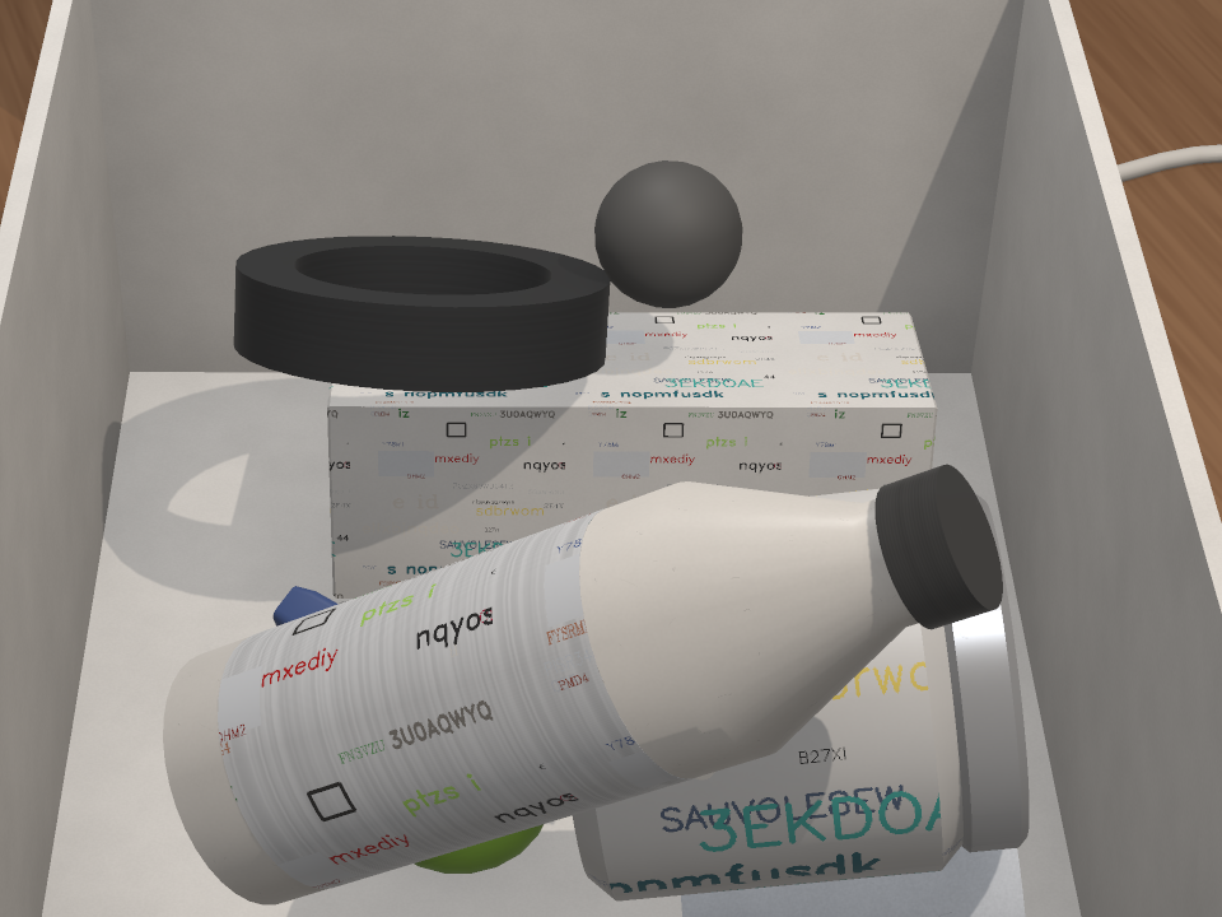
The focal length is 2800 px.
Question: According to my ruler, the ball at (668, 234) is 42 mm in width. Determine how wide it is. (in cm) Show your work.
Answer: True span ≈ 4.2 cm (your figure)
There's nothing to calculate: the width is 4.2 cm.
